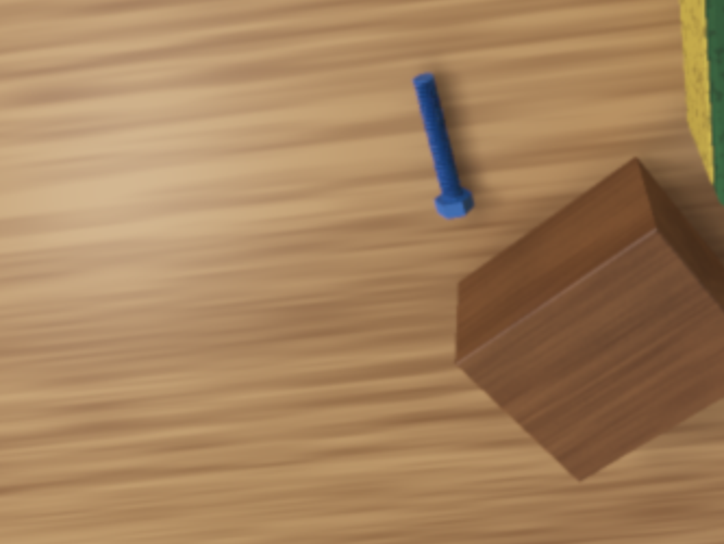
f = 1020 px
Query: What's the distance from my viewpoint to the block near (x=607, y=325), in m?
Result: 0.216 m
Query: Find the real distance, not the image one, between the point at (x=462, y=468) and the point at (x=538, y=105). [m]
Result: 0.11 m
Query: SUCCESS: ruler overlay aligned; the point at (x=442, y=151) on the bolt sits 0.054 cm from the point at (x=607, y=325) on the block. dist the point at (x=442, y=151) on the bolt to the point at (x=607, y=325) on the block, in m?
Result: That 0.054 cm doesn't fit this picture. I'd estimate 0.054 m.
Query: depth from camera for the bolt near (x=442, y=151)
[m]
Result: 0.23 m
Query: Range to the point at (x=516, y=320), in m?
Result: 0.218 m
